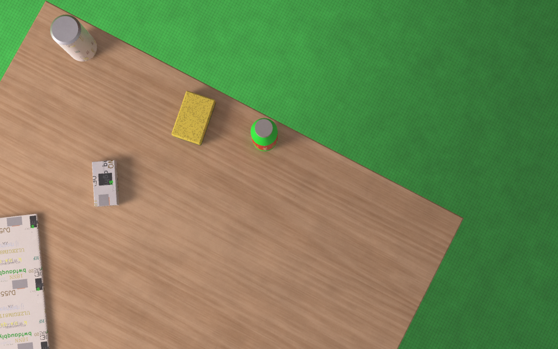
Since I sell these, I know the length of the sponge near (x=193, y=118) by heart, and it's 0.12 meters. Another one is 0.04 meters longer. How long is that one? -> That would be 0.16 meters.
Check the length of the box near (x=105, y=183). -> 0.11 meters end to end.
